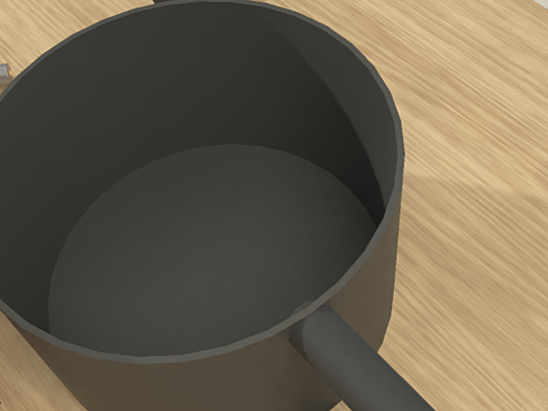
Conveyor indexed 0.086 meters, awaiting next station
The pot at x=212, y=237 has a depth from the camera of 0.489 meters.
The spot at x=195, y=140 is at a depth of 0.522 meters.
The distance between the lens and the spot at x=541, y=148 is 0.506 meters.
